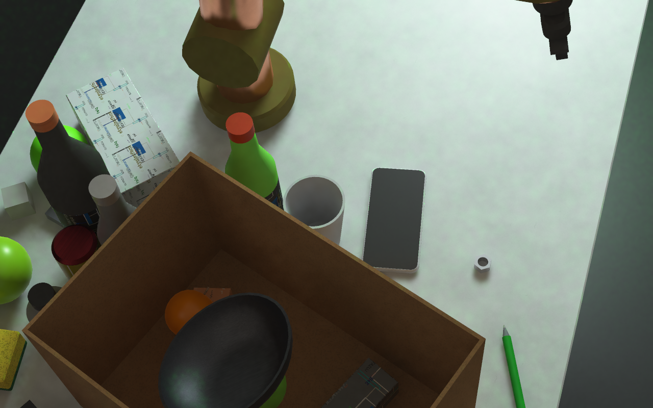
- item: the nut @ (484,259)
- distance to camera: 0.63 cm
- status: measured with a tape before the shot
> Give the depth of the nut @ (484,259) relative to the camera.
Roughly 130.8 cm. The 0.63 cm figure must have the wrong number or unit.
